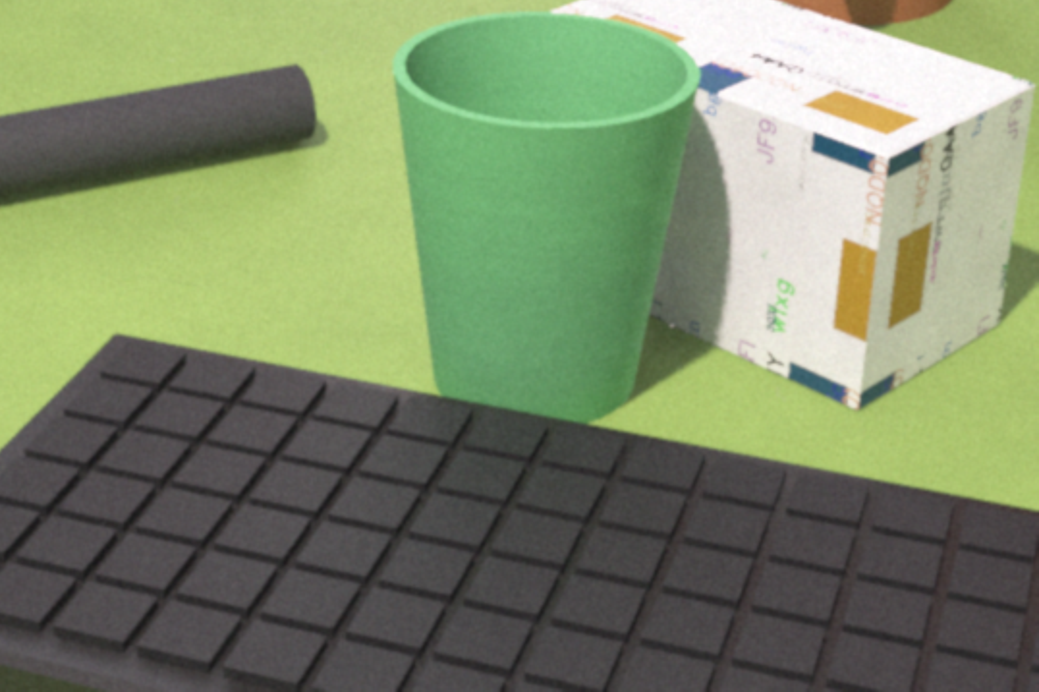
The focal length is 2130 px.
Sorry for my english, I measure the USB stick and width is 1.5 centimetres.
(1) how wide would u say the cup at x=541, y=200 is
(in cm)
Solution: Roughly 6.4cm.
